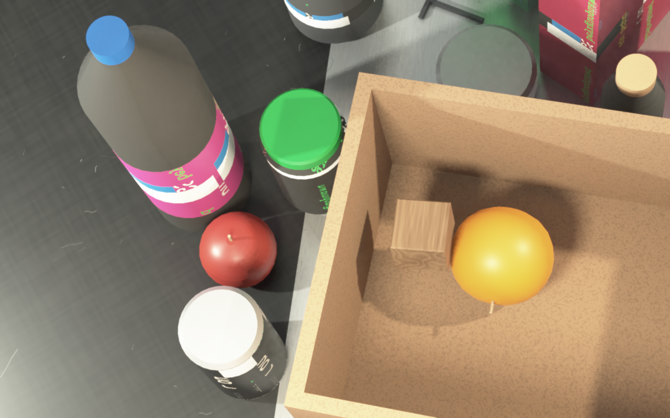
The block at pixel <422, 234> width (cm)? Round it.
5cm
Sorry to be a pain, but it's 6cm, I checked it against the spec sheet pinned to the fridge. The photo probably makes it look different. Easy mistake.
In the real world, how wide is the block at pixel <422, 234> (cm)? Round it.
6cm
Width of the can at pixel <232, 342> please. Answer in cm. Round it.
8cm
